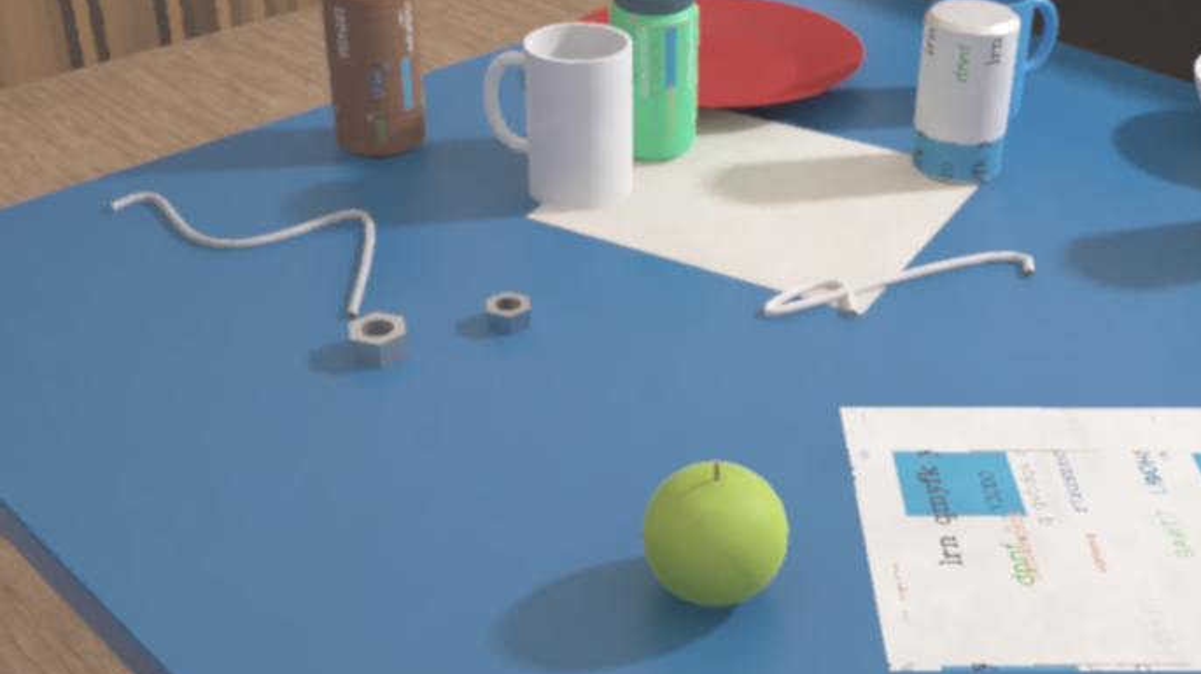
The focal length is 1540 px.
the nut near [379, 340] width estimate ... 3.1 centimetres
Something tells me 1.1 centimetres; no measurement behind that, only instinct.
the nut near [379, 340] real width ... 3.1 centimetres
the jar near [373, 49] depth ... 110.4 centimetres
